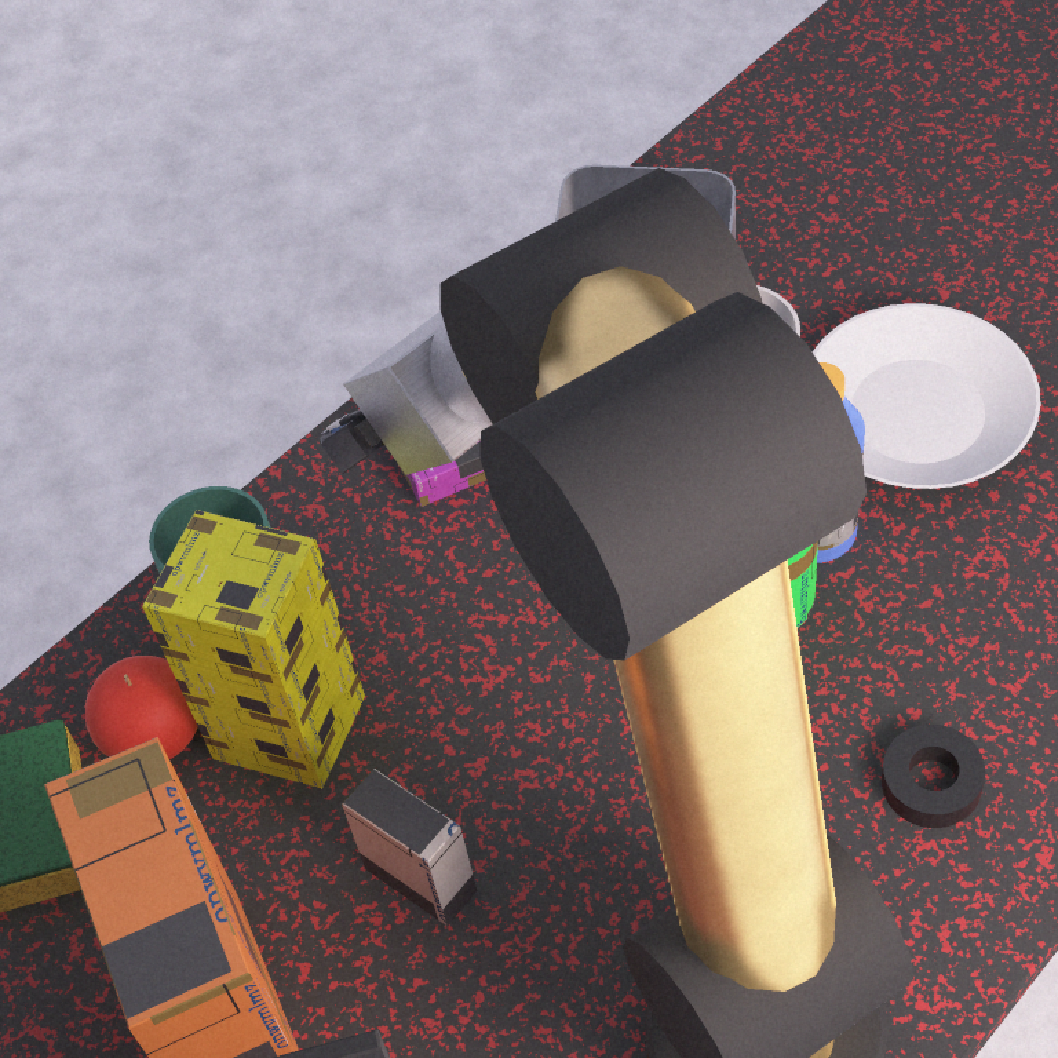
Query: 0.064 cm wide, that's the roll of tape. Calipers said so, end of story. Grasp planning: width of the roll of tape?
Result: That 0.064 cm doesn't fit this picture. I'd estimate 0.064 m.
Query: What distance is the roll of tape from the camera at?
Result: 1.218 m
